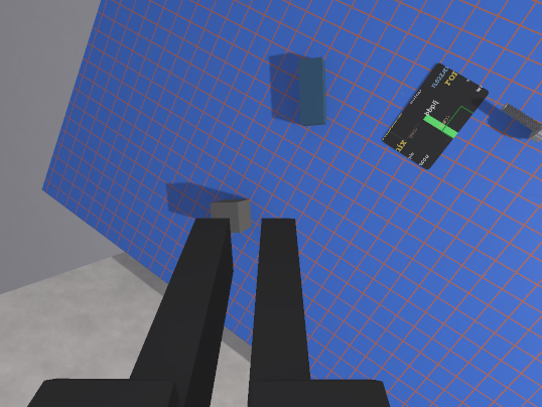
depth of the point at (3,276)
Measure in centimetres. 196.2 cm
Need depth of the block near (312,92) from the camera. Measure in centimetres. 33.7 cm
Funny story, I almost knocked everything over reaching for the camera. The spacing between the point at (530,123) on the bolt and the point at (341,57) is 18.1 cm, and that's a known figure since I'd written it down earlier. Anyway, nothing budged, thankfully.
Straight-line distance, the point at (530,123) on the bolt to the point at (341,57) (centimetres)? 18.1 cm
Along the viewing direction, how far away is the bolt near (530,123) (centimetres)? 28.4 cm
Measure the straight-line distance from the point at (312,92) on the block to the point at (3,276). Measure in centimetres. 235.8 cm
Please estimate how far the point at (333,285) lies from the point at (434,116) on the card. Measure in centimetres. 20.3 cm
